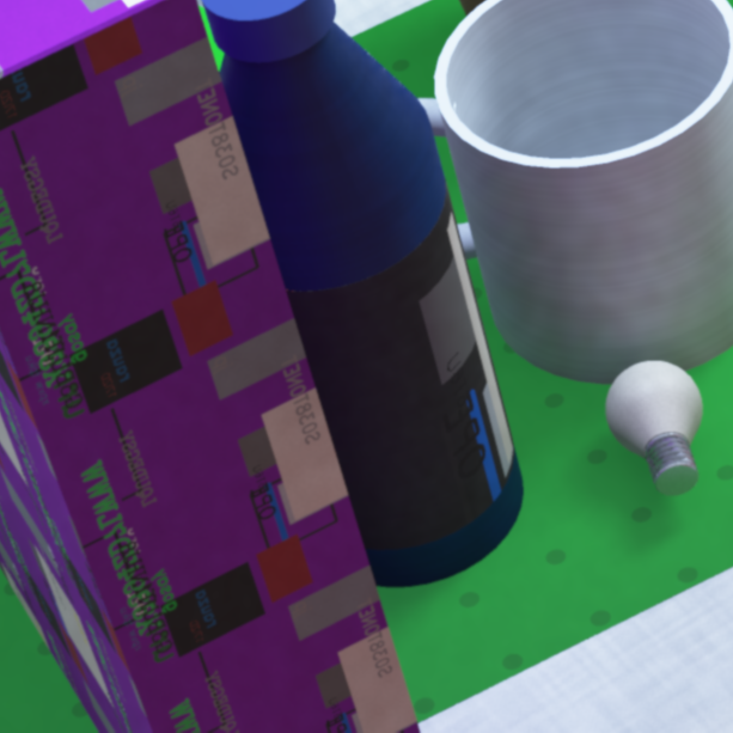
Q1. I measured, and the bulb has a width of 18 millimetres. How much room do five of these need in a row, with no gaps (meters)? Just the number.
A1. 0.09

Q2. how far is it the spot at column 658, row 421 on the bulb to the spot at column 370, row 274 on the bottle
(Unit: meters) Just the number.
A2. 0.087

